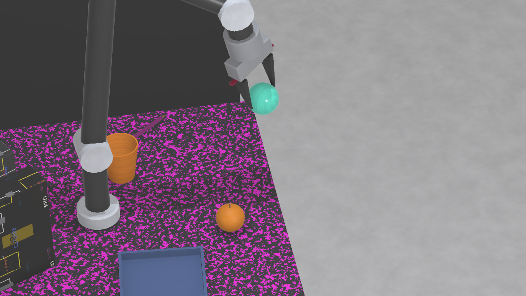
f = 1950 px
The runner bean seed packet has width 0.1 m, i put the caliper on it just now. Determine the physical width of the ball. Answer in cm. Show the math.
Depth ~ 396.9 cm
Edge pixels: (250, 99), (278, 97)
Size in the image = sqrt((278 - 250)**2 + (99 - 97)**2) = 28 px
Actual size = depth * size in the image / focal length = 396.9 * 28 / 1950 = 5.7 cm
